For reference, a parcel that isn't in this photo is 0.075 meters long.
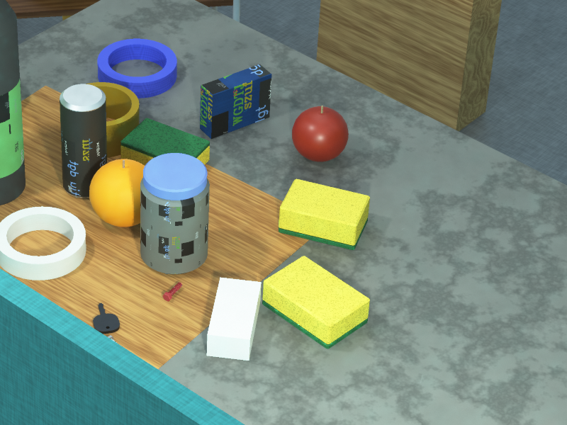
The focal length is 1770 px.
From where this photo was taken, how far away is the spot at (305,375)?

It's 1.89 meters away.

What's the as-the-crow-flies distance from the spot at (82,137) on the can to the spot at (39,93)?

Looks like 0.25 meters.

